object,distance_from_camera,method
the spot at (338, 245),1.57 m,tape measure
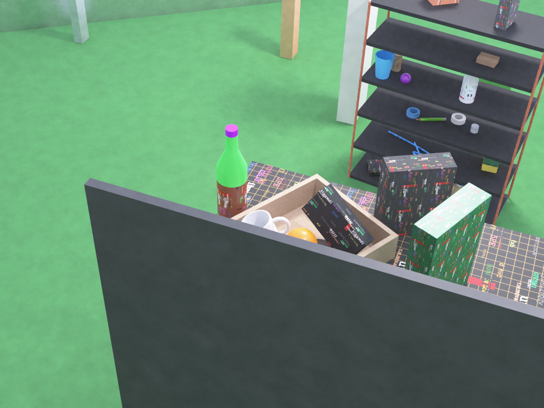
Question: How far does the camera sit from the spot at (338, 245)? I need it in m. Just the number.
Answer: 1.57

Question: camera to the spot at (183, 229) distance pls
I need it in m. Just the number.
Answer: 1.11

